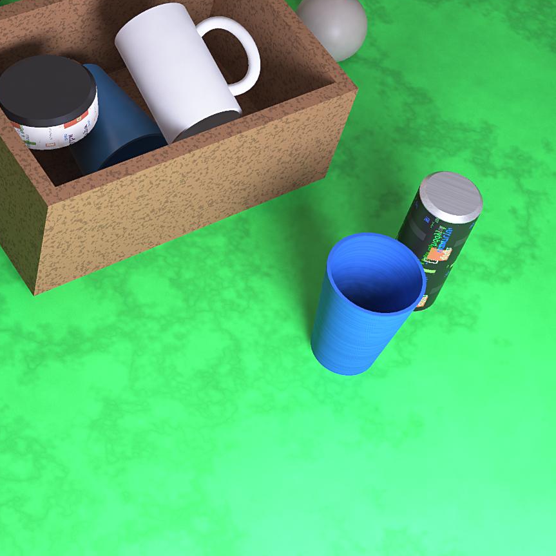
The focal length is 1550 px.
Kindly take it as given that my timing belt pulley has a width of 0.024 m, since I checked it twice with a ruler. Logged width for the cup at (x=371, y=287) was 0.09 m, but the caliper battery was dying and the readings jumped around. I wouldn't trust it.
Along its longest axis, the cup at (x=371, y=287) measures 0.12 m.
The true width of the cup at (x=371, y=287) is 0.07 m.
